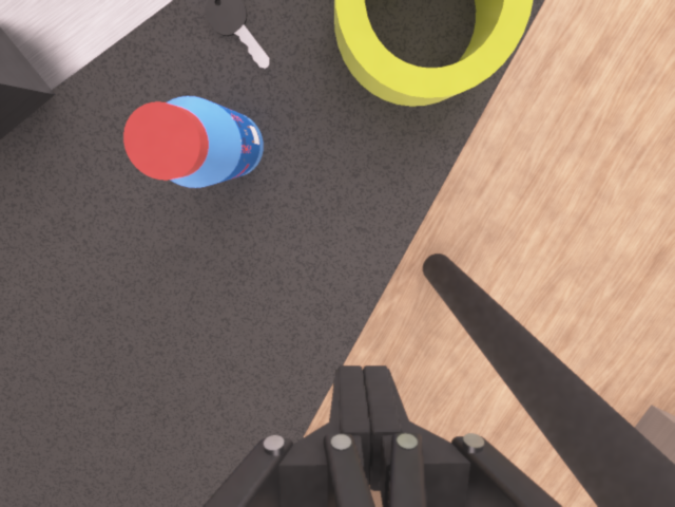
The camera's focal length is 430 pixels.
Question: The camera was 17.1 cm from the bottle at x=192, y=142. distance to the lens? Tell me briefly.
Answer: The bottle at x=192, y=142 has a depth from the camera of 17.1 cm.

